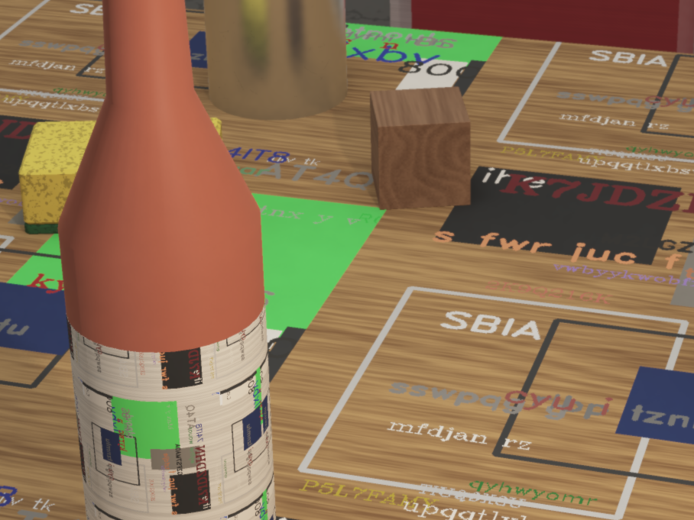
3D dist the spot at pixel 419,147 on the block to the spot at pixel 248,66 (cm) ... 17
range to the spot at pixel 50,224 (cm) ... 118
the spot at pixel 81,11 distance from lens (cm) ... 151
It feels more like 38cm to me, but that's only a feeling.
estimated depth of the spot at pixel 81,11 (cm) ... 151
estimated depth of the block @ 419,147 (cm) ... 118
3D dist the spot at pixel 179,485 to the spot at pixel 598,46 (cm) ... 72
